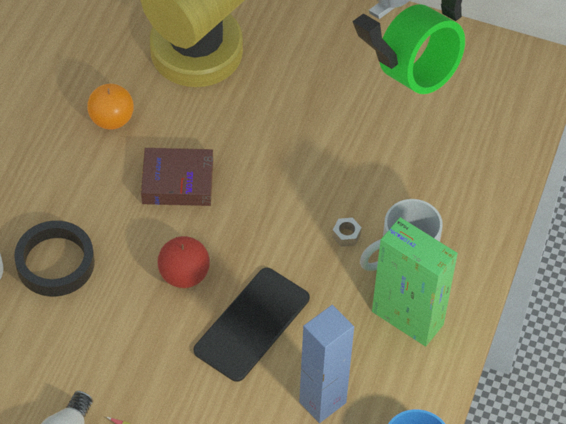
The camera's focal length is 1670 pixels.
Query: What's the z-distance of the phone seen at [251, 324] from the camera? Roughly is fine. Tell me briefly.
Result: 2.1 metres from the camera.
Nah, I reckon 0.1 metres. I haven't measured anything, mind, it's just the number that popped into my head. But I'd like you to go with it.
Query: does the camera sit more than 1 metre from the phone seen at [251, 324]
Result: Yes.
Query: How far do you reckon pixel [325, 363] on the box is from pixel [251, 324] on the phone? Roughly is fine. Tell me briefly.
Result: 0.2 metres or so.
